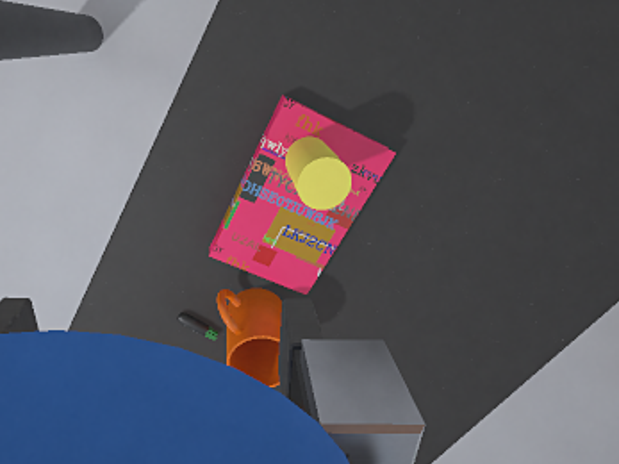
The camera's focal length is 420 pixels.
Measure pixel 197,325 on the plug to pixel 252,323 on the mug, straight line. 3.9 inches.
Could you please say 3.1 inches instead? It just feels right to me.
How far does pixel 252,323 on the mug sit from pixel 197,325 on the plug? 3.9 inches.
